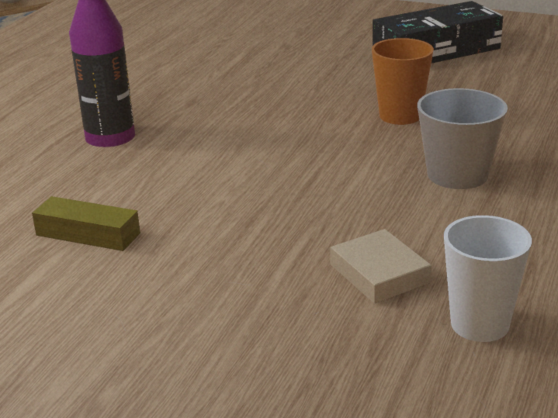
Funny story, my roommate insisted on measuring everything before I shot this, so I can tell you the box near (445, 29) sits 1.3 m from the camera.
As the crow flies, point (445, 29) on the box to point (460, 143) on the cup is 0.377 m.
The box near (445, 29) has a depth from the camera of 1.3 m.
